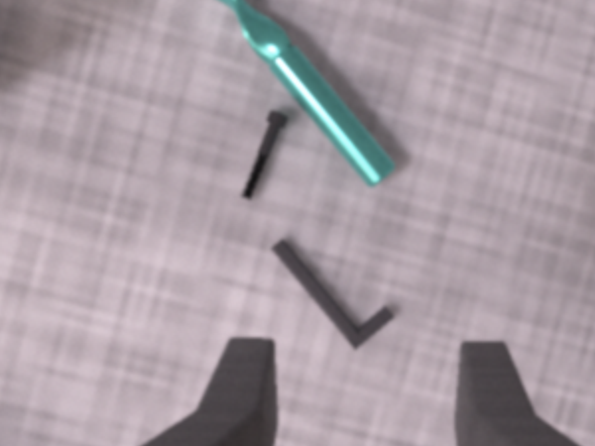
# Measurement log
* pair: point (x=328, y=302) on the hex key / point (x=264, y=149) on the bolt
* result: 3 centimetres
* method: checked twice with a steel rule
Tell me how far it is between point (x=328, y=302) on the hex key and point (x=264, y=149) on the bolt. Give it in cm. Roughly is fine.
3 centimetres
